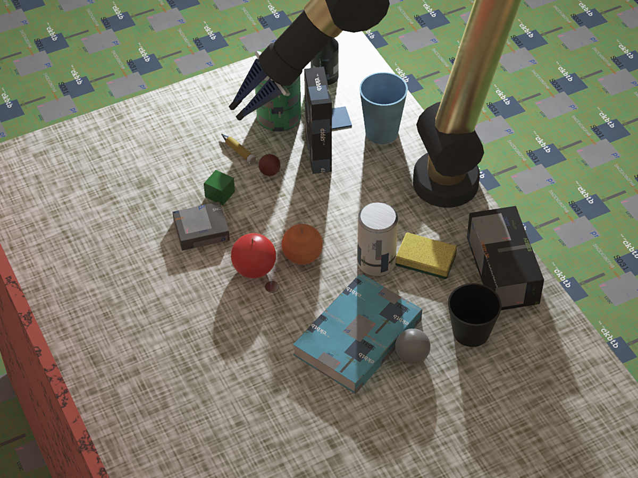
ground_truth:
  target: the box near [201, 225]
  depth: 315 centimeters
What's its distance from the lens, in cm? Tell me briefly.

The z-distance from the camera to the box near [201, 225] is 315 centimeters.

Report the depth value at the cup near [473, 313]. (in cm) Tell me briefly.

The distance from the camera to the cup near [473, 313] is 301 centimeters.

